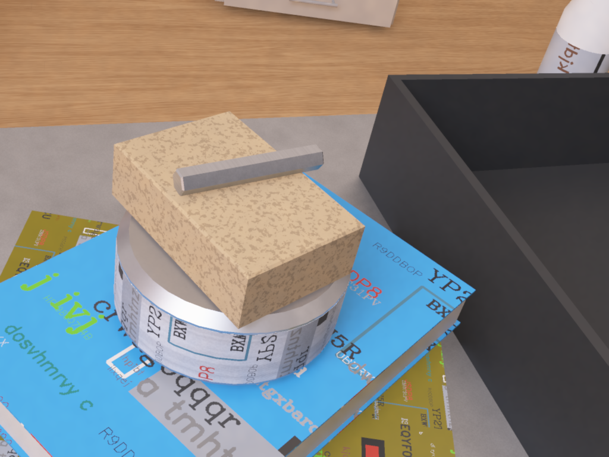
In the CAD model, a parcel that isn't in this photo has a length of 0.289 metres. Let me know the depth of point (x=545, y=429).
Close to 0.351 metres.
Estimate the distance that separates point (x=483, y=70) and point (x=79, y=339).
It's about 2.396 metres.
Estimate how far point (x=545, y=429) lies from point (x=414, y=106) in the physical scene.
I get 0.185 metres.
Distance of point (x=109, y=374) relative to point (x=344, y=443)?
About 0.09 metres apart.
